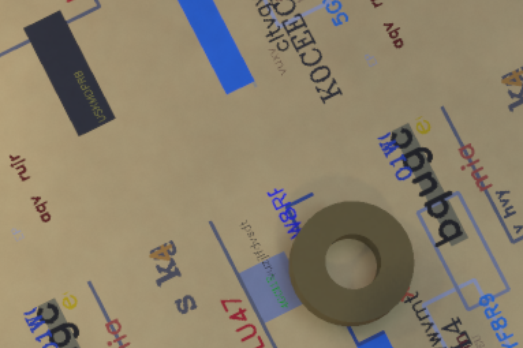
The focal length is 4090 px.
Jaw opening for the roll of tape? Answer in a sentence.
The width across the roll of tape works out to 0.07 metres.
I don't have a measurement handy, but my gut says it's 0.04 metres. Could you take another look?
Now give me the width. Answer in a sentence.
For the roll of tape, the width is 0.07 metres.
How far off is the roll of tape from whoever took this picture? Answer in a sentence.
The depth of the roll of tape is 2.34 metres.
